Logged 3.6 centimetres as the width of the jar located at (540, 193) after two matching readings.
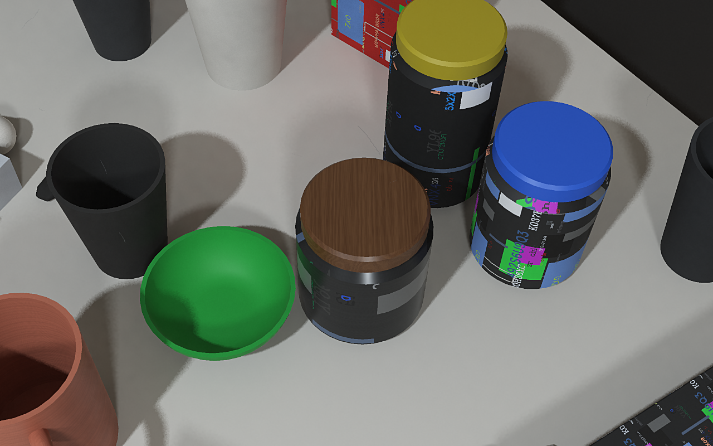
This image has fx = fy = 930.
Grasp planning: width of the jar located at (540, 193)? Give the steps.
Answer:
Physical span ~ 3.6 cm (your figure)
No estimate is needed, so the answer is 3.6 cm.
